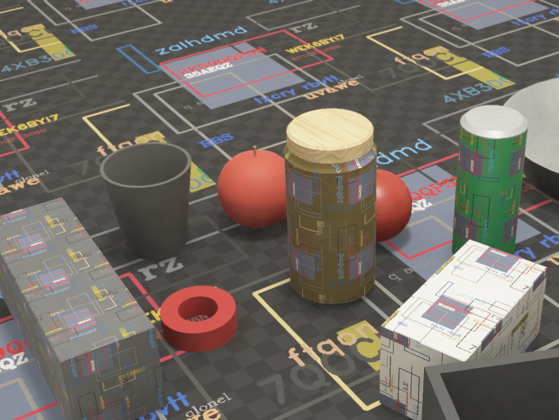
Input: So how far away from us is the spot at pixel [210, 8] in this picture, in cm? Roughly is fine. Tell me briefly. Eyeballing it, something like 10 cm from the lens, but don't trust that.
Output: Measured from the camera, the spot at pixel [210, 8] is 136 cm away.
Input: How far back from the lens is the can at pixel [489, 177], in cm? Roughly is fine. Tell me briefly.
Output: The can at pixel [489, 177] sits 76 cm from the camera.
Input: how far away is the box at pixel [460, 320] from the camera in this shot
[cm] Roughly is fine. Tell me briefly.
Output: In camera coordinates, the box at pixel [460, 320] has a depth of 64 cm.
